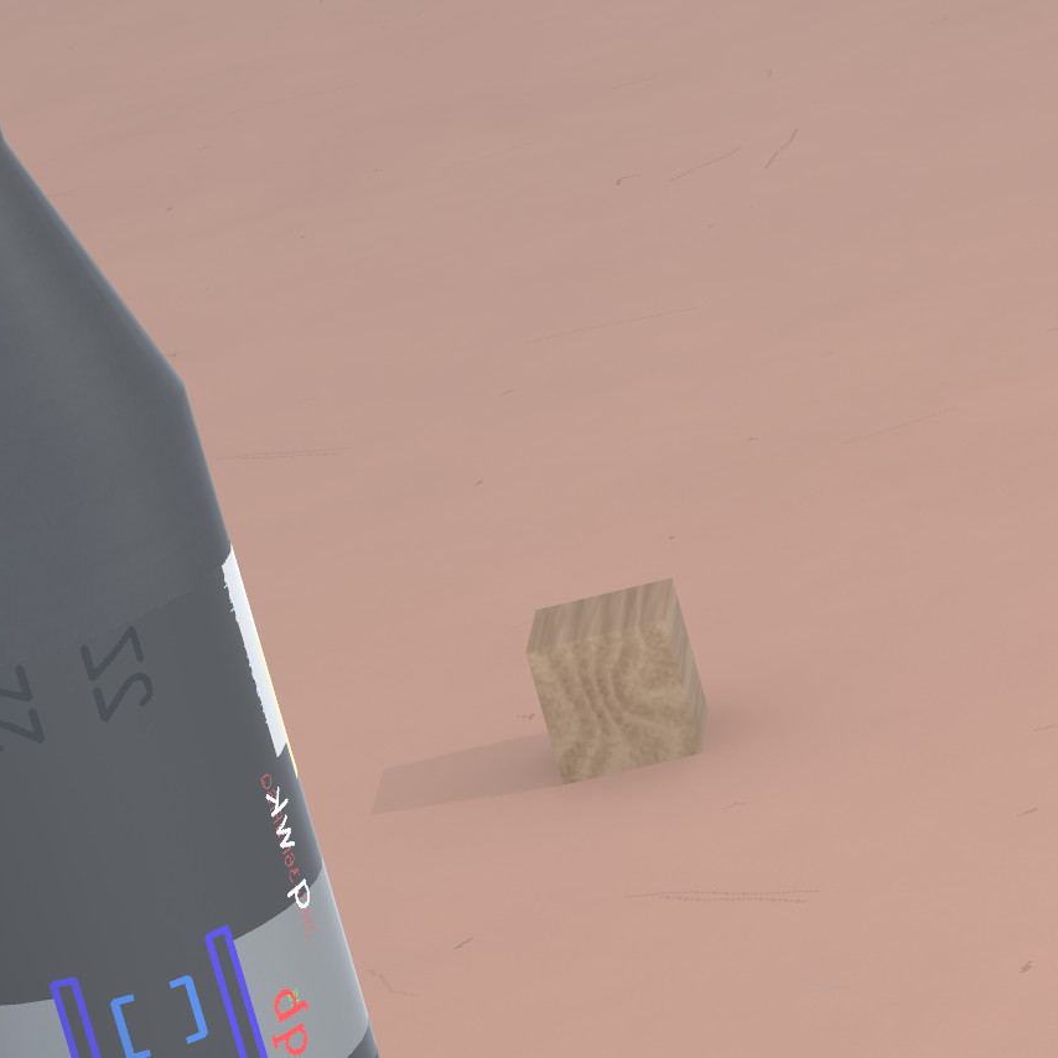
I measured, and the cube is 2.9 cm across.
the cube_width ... 2.9 cm
